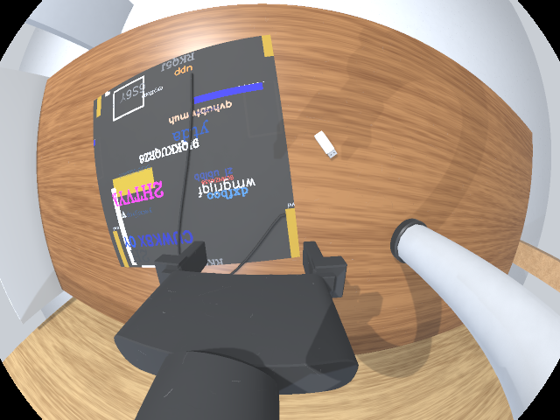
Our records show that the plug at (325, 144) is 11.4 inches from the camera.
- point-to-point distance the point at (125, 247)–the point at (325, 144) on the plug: 17.9 inches
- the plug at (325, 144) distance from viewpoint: 11.4 inches
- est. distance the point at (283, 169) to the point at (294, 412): 22 inches
